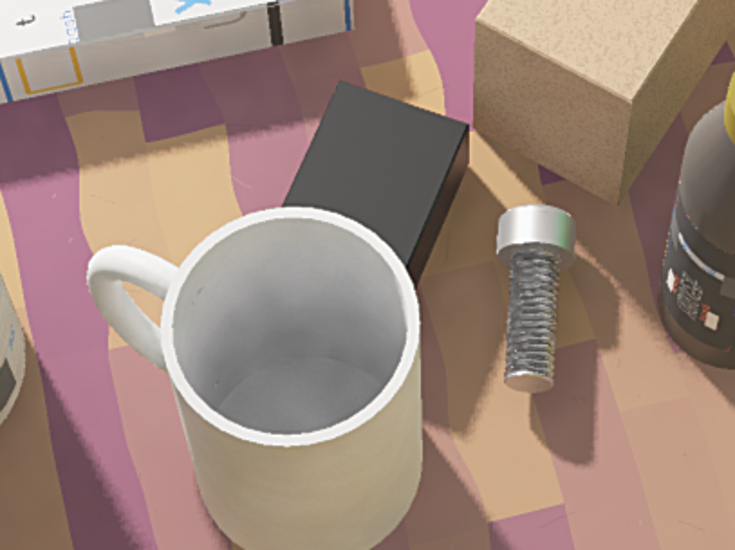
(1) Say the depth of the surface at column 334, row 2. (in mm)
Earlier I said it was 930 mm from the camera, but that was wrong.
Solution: 817
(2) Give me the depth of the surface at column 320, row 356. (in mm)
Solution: 782
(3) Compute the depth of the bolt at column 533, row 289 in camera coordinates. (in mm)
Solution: 774
